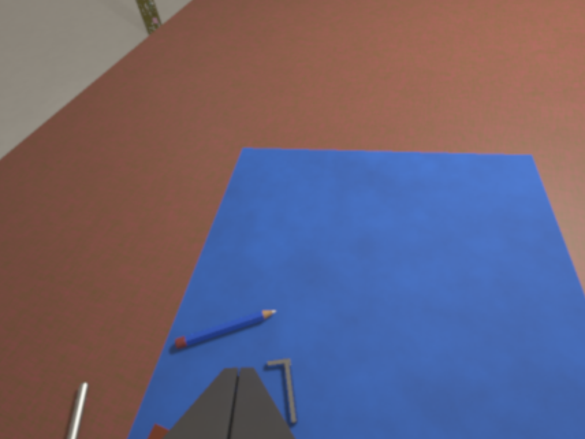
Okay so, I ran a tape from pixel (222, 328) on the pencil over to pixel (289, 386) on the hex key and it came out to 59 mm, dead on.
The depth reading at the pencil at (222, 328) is 245 mm.
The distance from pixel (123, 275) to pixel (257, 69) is 347 mm.
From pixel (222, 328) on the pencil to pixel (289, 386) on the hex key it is 59 mm.
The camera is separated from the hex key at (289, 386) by 220 mm.
